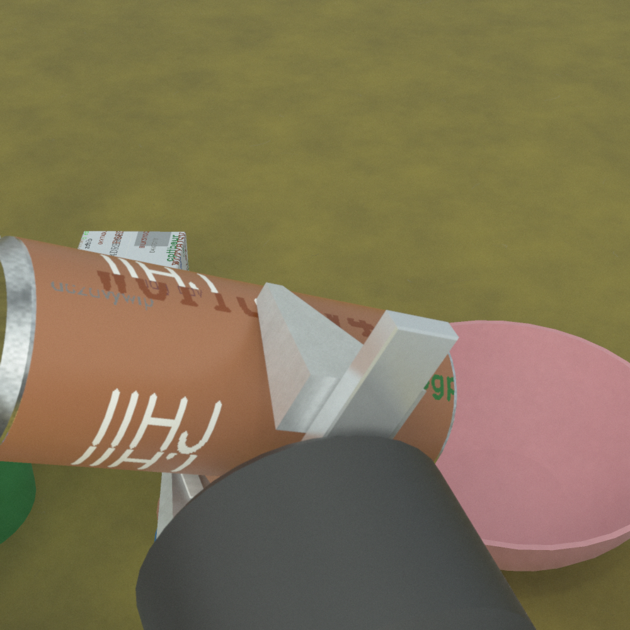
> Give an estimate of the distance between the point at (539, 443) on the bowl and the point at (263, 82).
Around 0.554 m.
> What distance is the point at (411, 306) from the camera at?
Around 0.698 m.
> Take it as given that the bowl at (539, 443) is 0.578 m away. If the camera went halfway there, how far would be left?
0.289 m.
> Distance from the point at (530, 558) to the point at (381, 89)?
Around 0.633 m.
